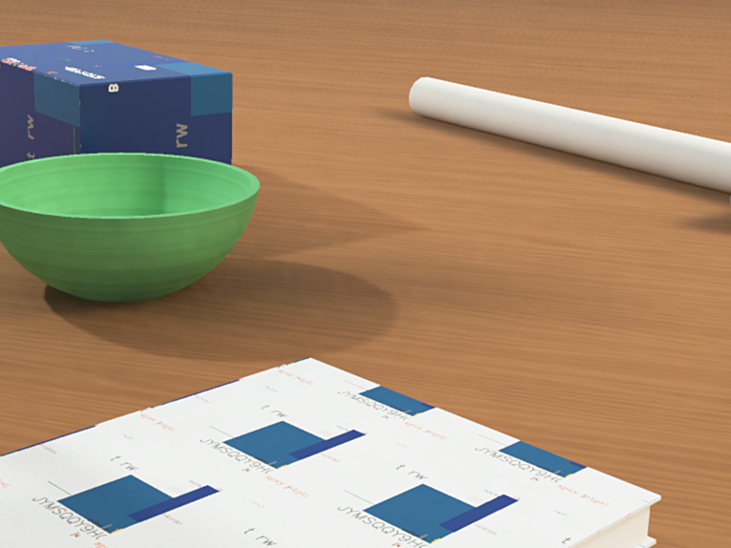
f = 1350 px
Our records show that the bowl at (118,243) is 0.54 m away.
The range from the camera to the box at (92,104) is 0.66 m.
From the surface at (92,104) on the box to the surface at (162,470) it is 0.31 m.
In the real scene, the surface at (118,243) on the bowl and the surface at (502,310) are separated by 0.17 m, point to point.
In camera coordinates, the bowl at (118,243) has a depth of 0.54 m.
